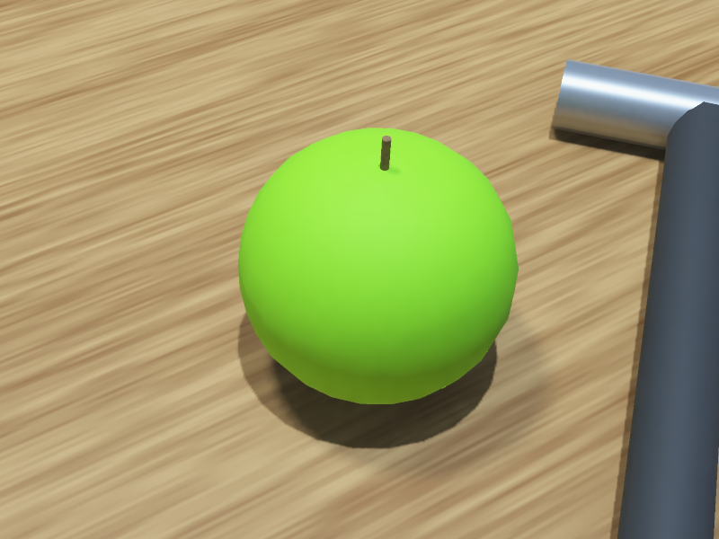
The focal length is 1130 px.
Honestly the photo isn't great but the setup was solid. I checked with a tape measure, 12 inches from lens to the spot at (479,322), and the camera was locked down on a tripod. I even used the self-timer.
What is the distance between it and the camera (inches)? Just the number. 12
